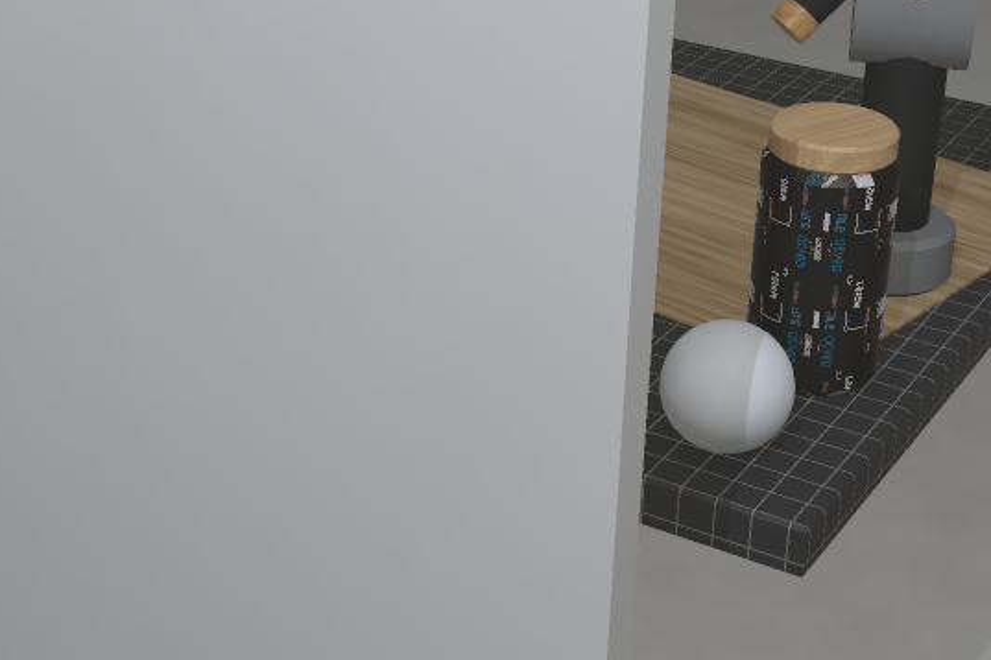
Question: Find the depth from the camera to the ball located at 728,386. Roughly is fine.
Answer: ~103 centimetres.

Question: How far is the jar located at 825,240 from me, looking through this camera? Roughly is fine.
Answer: ~108 centimetres.

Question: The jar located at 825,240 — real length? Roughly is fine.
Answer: ~15 centimetres.

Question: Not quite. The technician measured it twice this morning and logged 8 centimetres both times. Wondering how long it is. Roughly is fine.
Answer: 8 centimetres.

